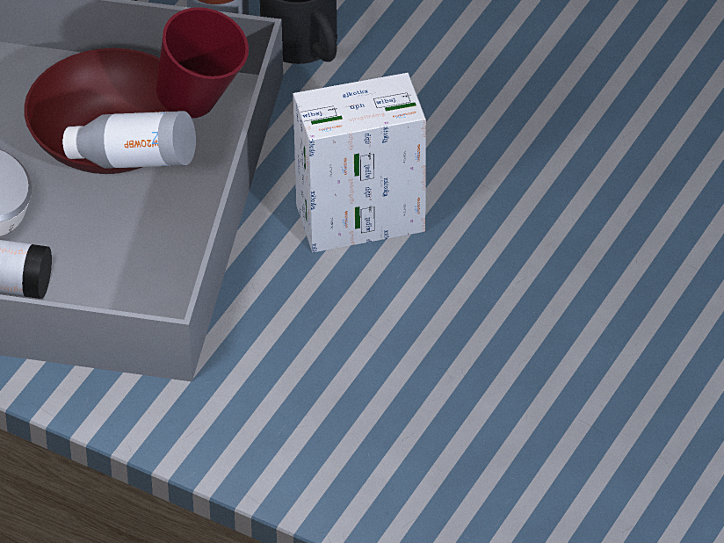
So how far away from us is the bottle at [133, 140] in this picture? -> The camera is 351 centimetres from the bottle at [133, 140].
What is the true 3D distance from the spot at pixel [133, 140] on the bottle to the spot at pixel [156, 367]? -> My estimate is 22 centimetres.
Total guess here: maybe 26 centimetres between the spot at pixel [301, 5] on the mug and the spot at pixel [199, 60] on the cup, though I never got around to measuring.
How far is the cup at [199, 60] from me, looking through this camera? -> That's 362 centimetres.
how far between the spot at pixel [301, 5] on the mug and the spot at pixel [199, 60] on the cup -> They're about 12 centimetres apart.
